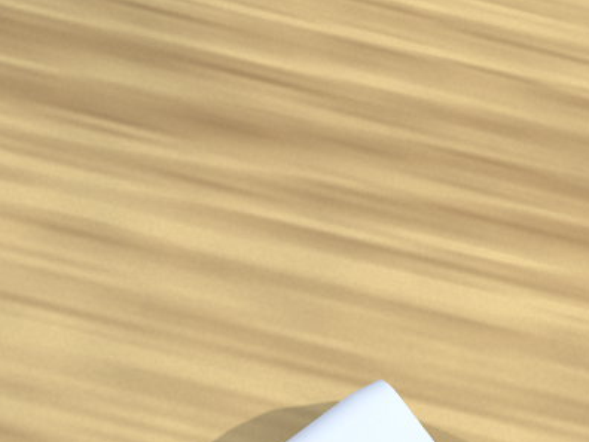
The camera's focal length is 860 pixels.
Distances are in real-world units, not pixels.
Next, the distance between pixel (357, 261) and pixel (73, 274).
about 2.2 inches
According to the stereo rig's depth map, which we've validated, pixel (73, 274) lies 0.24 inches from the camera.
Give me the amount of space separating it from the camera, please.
0.24 inches can't be right. It looks like about 6.7 inches.
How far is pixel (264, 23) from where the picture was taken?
about 7.9 inches
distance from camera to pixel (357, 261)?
about 7 inches
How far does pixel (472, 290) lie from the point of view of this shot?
about 7 inches
